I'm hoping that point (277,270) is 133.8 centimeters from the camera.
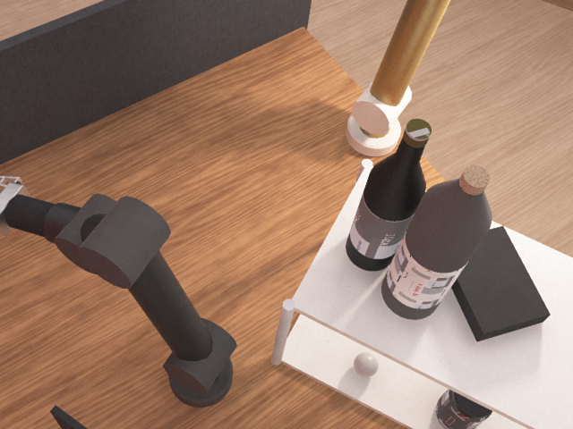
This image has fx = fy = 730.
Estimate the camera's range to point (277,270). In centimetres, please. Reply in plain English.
Point (277,270) sits about 134.4 centimeters away.
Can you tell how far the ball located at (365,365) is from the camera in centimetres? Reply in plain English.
About 121.1 centimeters.
